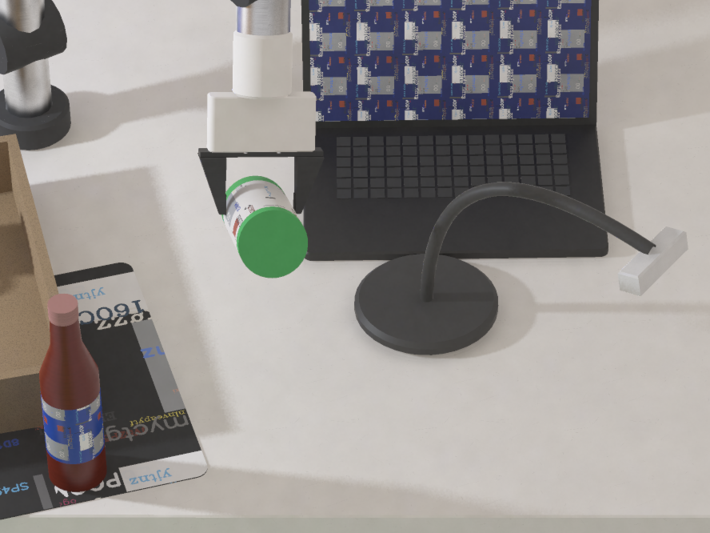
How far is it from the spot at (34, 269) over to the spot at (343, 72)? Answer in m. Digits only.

0.44

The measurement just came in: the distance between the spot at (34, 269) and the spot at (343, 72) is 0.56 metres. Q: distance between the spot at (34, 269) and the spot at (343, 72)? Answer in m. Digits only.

0.56

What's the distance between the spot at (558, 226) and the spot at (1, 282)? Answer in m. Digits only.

0.79

